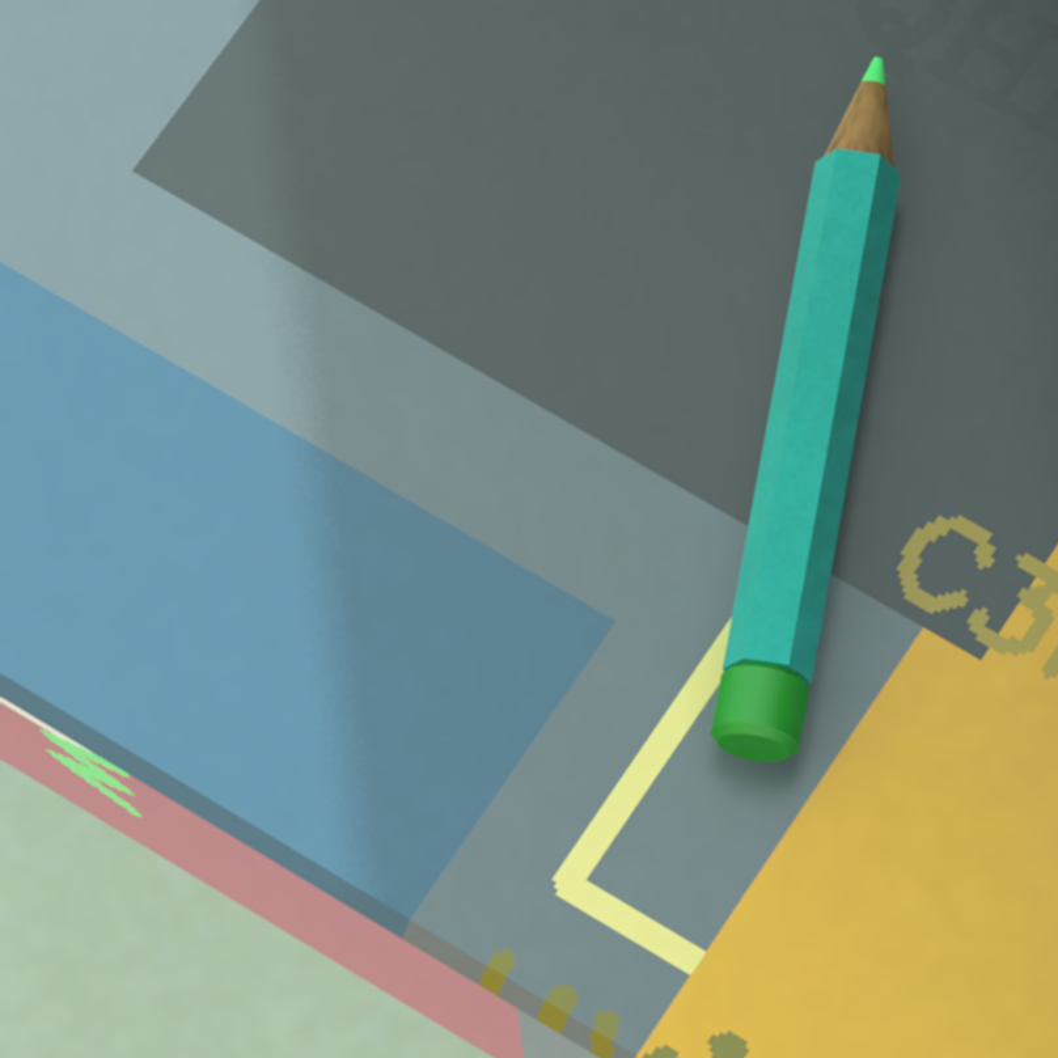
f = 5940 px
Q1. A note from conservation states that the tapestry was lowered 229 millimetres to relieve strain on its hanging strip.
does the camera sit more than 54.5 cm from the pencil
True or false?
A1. true

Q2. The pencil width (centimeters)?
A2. 1 cm

